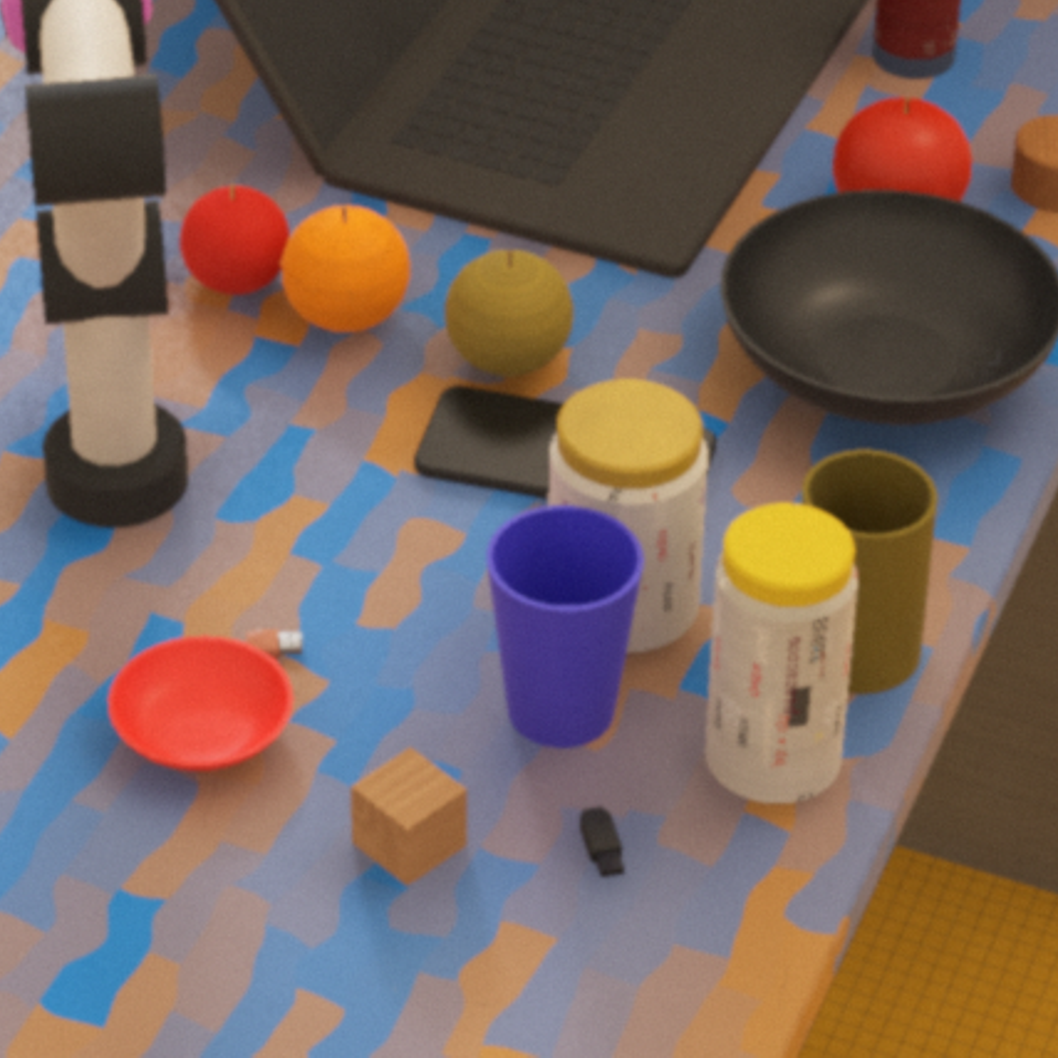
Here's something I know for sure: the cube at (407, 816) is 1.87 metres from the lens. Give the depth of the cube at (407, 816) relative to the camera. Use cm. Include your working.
Distance: about 187.0 cm (your figure)
There's nothing to calculate: the depth is 187.0 cm.
